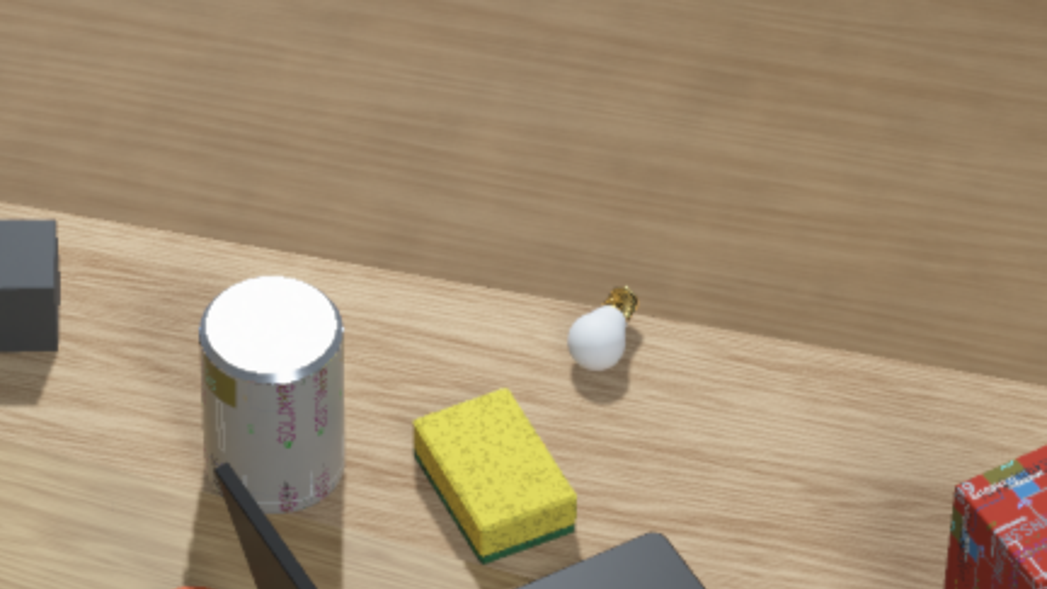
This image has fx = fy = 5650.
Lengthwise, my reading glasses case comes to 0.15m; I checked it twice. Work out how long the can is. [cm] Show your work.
Distance ≈ 292.4 cm
Edge pixels: (270, 277), (274, 512)
Span in the image = √((274 - 270)² + (512 - 277)²) = 235 px
True span = distance · span in the image / focal length = 292.4 · 235 / 5650 = 12.2 cm
